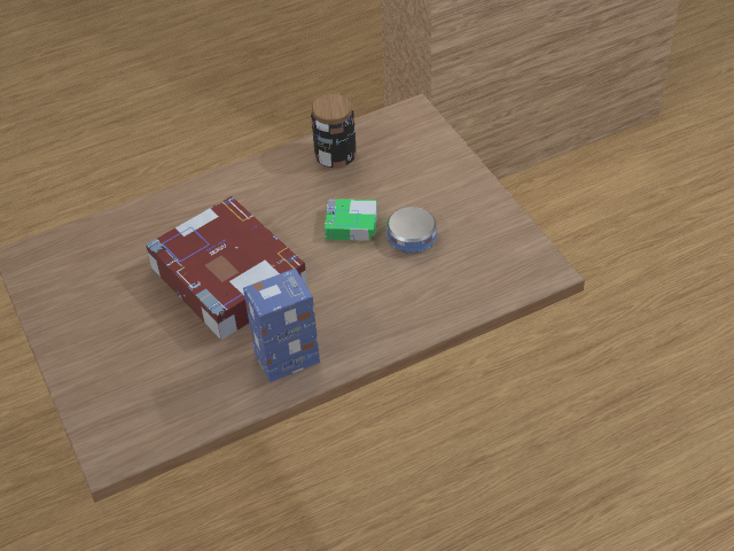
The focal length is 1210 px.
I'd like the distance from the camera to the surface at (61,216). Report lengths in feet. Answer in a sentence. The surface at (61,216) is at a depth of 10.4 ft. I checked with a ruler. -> The depth is 10.4 ft.
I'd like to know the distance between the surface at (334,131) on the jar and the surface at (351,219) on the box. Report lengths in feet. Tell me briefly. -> 0.5 ft
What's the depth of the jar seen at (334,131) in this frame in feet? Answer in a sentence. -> That's 6.6 ft.
